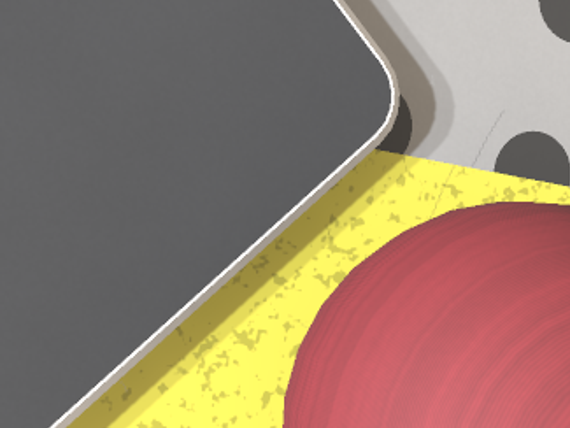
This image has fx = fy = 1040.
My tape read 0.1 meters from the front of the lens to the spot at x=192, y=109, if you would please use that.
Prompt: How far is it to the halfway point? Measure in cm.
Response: 5

